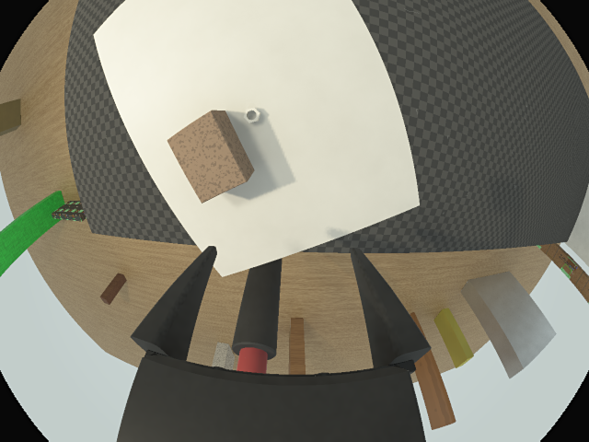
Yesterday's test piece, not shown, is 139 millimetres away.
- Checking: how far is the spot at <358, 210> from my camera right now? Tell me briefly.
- Estimated at 213 millimetres.
